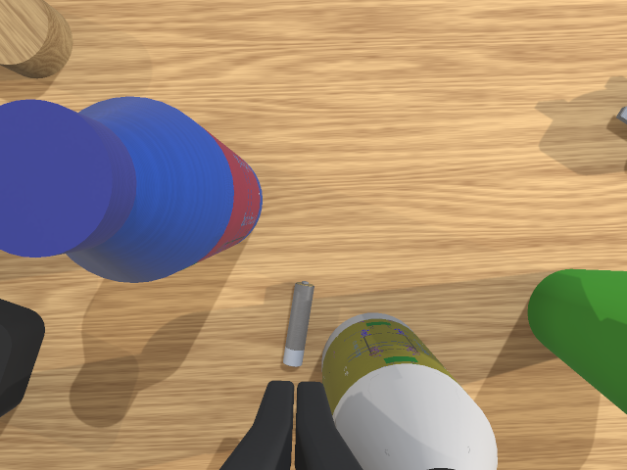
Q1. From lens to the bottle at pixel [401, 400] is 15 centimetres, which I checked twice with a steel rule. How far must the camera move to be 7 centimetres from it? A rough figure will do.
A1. 8 centimetres

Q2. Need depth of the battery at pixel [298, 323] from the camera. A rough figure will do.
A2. 25 centimetres

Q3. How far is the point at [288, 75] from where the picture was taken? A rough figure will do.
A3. 25 centimetres

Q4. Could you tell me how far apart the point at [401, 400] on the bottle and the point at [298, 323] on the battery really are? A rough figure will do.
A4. 10 centimetres

